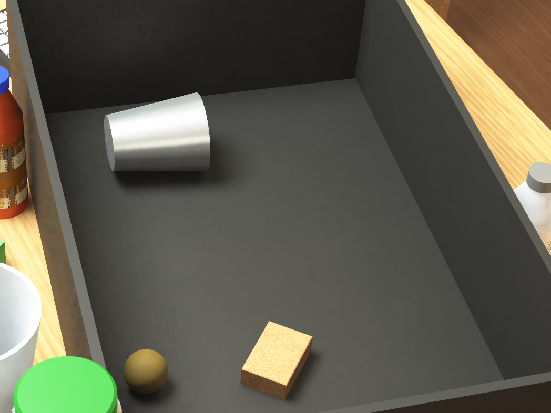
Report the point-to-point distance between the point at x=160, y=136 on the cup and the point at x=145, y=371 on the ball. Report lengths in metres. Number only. 0.29
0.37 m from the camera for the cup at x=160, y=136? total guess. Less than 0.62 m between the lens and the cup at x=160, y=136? no
